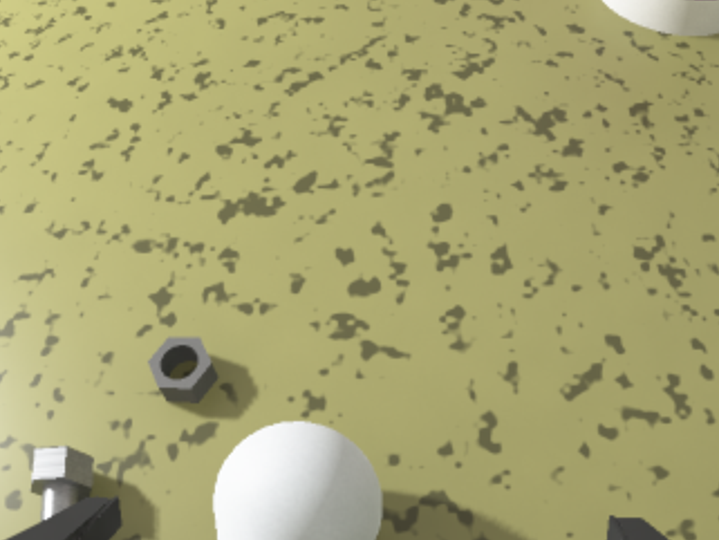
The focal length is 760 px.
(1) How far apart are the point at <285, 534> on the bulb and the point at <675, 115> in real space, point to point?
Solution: approx. 16.4 centimetres
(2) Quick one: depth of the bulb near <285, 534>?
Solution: approx. 11.6 centimetres
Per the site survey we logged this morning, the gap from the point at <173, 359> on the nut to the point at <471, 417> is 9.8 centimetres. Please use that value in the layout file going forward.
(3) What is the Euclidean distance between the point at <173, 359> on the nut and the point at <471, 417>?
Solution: 9.8 centimetres
